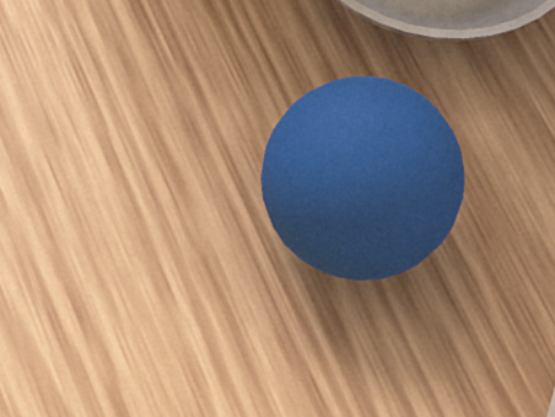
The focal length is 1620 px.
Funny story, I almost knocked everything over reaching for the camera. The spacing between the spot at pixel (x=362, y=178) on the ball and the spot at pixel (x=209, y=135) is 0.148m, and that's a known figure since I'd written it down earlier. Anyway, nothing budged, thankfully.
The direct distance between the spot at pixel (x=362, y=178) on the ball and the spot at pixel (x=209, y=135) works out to 0.148m.
